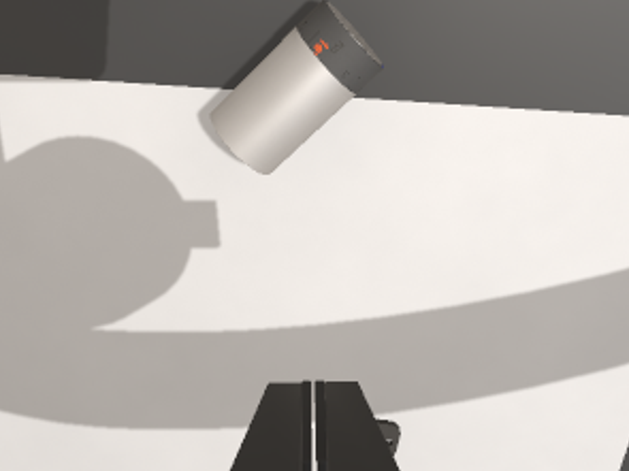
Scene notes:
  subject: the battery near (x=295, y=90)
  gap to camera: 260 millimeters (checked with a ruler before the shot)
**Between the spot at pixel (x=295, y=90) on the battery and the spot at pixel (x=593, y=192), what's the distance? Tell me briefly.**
141 millimeters

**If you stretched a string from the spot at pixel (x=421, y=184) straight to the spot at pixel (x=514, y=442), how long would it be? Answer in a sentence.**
I get 155 millimeters.

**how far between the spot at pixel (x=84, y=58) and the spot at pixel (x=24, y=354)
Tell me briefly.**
Straight line: 149 millimeters.

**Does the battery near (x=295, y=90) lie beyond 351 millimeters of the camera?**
no

